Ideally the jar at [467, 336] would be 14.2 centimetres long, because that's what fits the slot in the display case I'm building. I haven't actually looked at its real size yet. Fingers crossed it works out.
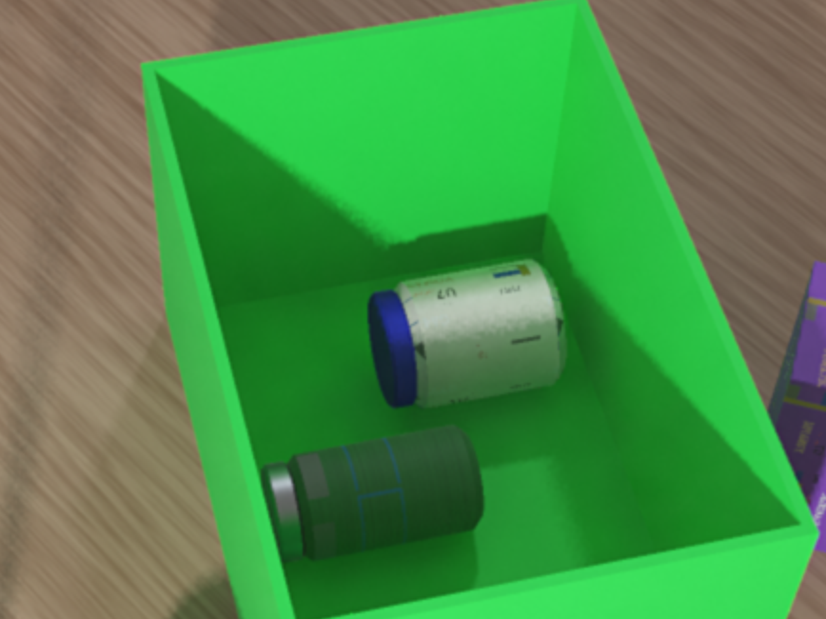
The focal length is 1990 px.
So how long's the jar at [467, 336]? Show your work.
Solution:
Depth ≈ 121.2 cm
Edges: (371, 352), (562, 318)
Apparent size = √((562 − 371)² + (352 − 318)²) = 194 px
True size = depth × apparent size ÷ focal length = 121.2 × 194 ÷ 1990 = 11.8 cm
